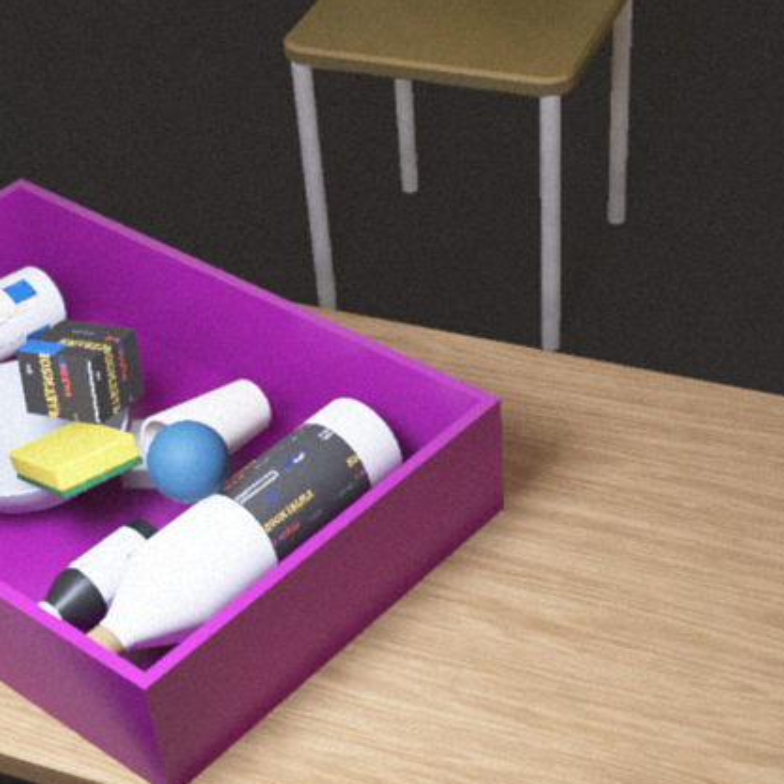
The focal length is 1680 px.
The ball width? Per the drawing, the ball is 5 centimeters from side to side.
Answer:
5 centimeters
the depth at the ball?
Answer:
102 centimeters
